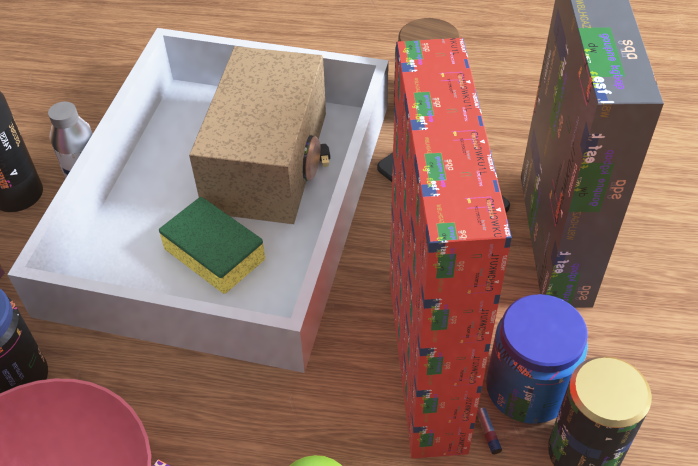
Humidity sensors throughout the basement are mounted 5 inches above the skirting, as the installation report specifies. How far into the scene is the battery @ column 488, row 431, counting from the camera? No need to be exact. 32 inches from the camera.
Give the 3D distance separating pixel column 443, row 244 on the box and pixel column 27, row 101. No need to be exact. Just about 30 inches.
